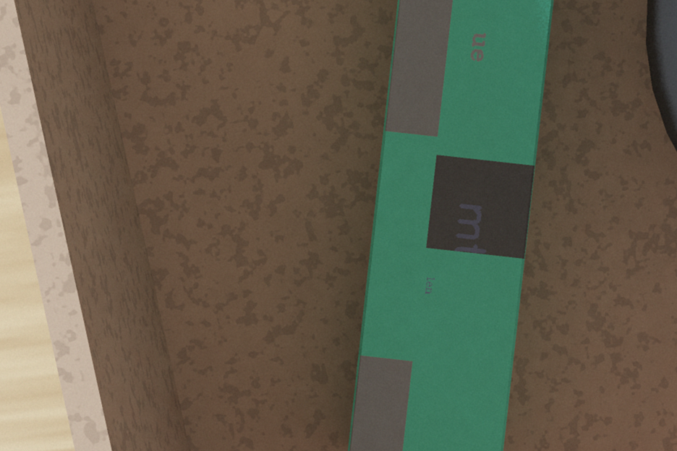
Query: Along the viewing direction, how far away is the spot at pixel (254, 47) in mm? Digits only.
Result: 486
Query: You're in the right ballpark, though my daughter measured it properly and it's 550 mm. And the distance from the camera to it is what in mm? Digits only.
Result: 550
